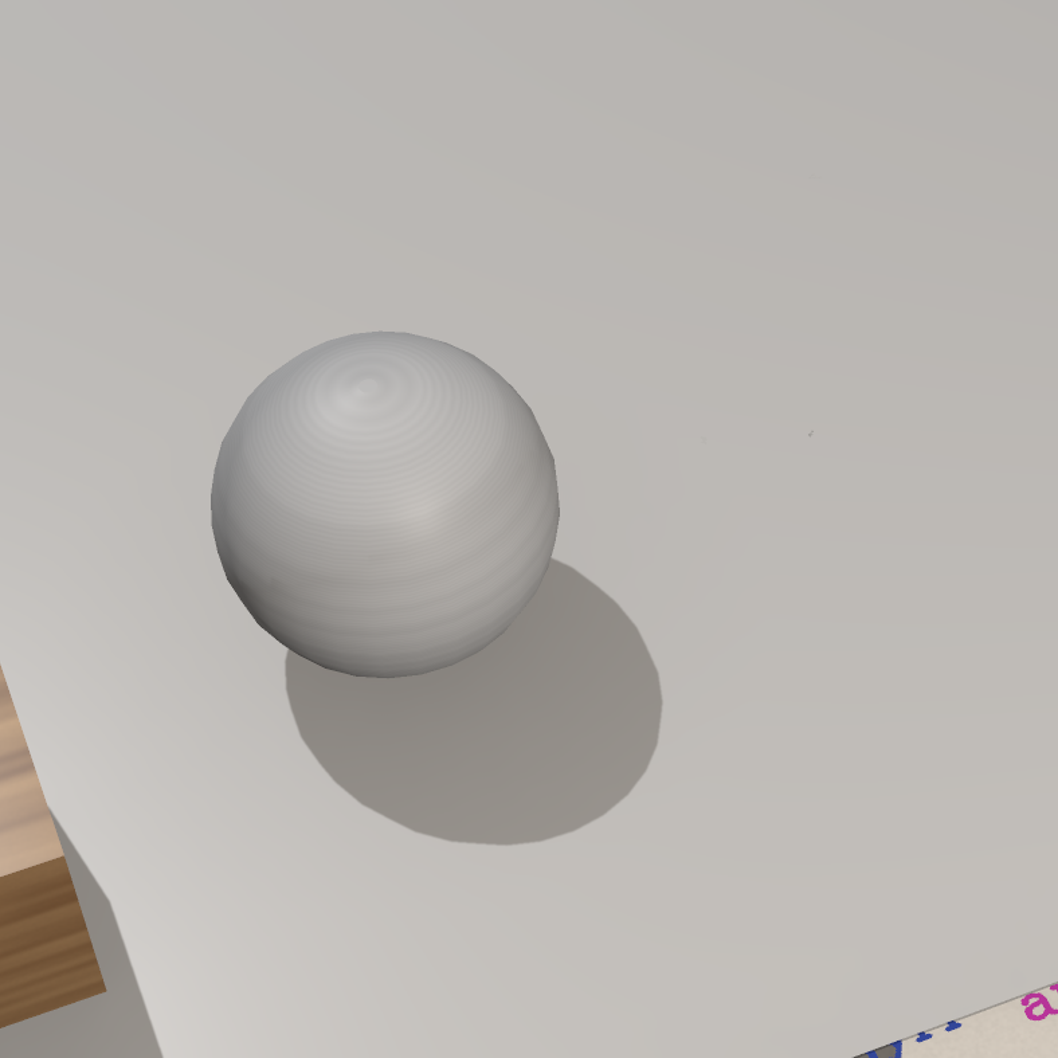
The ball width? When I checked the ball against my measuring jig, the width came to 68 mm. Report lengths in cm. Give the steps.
Real size = 6.8 cm (your figure)
No estimate is needed, so the answer is 6.8 cm.
